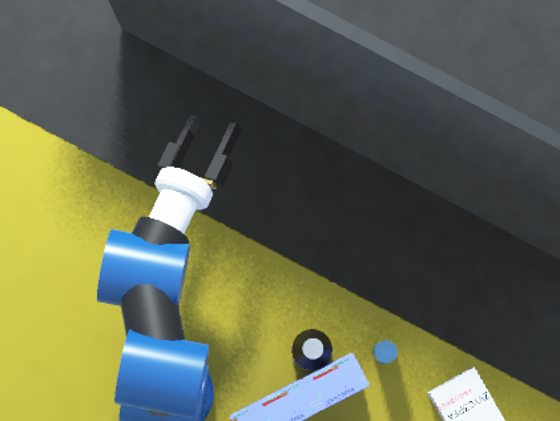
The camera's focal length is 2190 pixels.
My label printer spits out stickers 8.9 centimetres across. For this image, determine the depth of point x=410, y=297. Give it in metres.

4.23 m.

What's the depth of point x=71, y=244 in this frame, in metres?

3.38 m.

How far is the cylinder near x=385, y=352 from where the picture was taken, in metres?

3.28 m.

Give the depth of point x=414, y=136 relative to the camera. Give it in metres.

3.61 m.

